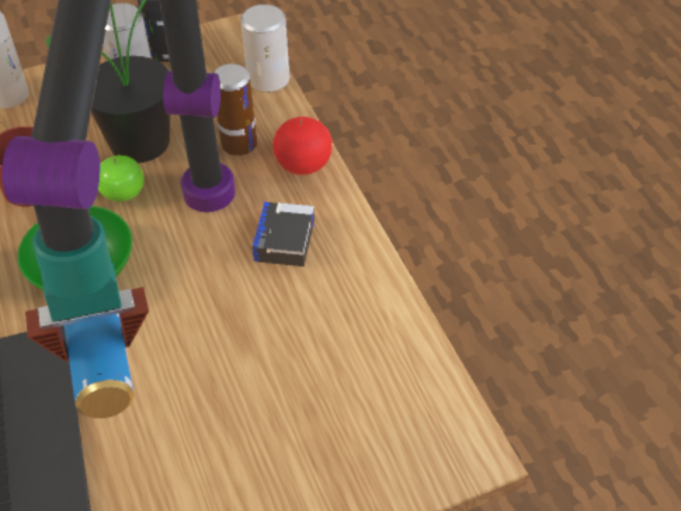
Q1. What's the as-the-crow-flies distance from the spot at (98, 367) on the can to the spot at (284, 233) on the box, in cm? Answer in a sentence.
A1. The segment joining the spot at (98, 367) on the can and the spot at (284, 233) on the box has a length of 43.9 cm.

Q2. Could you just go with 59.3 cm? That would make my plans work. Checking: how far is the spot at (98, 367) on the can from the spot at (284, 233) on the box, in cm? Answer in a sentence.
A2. A string stretched from the spot at (98, 367) on the can to the spot at (284, 233) on the box would measure 43.9 cm.

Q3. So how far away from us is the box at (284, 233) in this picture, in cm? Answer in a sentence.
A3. The depth at the box at (284, 233) is 131.6 cm.

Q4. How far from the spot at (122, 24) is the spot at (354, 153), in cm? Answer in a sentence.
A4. Measured point to point, the spot at (354, 153) and the spot at (122, 24) are 135.1 cm apart.

